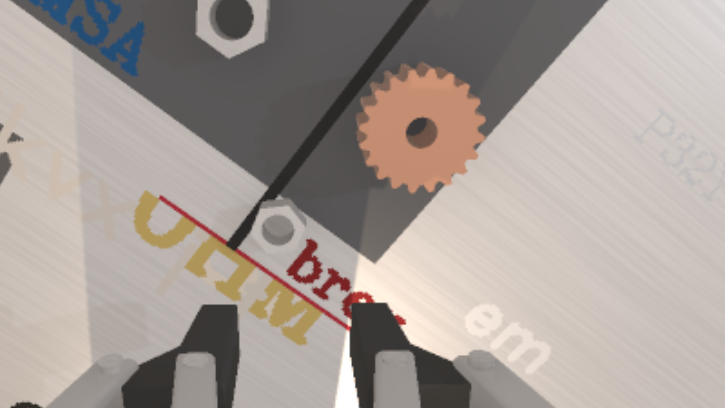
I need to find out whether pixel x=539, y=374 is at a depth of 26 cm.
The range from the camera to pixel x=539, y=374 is 18 cm.
